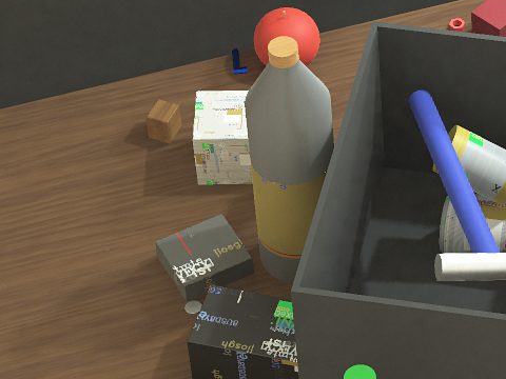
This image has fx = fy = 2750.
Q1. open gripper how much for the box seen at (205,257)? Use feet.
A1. Probably around 0.3ft.

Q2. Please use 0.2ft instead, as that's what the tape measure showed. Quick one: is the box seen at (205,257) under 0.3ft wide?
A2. Yes.

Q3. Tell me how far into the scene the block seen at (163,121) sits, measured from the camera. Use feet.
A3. The depth is 7.2ft.

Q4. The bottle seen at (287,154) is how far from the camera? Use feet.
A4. Depth: 6.6ft.

